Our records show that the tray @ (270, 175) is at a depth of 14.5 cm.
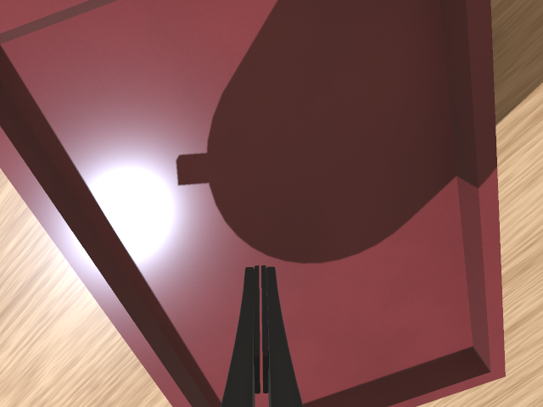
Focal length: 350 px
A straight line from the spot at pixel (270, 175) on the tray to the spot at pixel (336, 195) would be 3.1 cm long.
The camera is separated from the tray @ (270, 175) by 14.5 cm.
